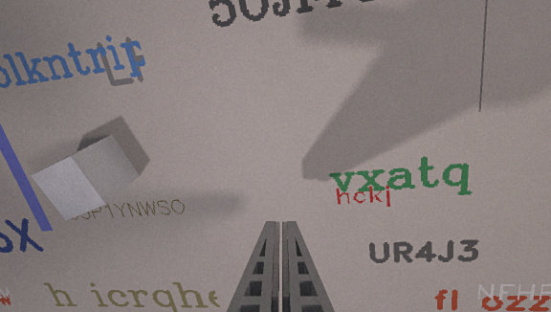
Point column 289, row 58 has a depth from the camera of 118 millimetres.
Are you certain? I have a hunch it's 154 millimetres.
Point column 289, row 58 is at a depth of 118 millimetres.
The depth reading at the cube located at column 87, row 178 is 130 millimetres.
